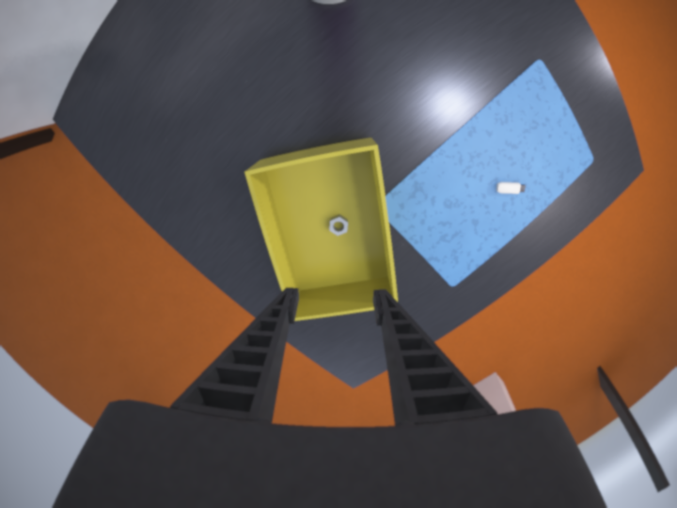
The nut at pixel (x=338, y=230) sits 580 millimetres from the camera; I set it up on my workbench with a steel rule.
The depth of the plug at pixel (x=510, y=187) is 529 millimetres.
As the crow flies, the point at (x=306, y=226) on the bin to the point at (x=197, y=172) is 240 millimetres.
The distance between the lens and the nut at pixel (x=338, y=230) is 580 millimetres.
